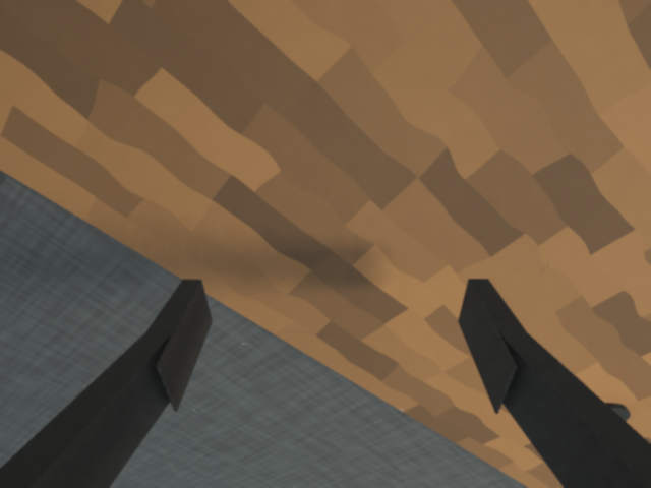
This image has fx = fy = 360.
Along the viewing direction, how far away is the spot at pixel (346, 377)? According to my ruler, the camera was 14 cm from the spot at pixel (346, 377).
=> I'll go with the given 14 cm.
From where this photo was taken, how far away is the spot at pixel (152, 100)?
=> It's 8.4 cm away.
